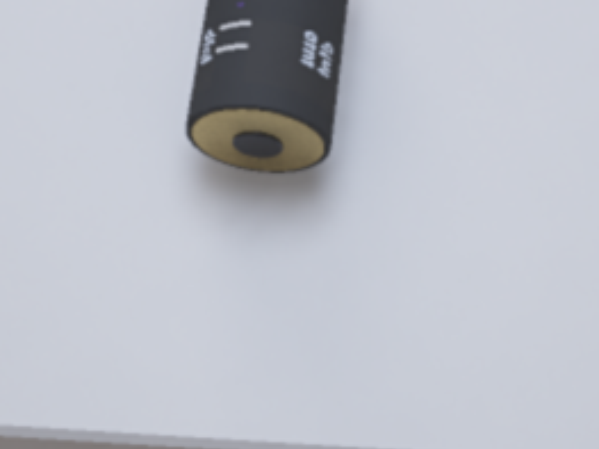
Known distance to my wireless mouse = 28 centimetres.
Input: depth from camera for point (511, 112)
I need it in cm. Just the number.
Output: 26.6
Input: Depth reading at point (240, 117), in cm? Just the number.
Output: 23.4
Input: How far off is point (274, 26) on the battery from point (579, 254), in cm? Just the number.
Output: 8.8
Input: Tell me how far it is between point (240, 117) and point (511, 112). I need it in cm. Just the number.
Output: 7.2
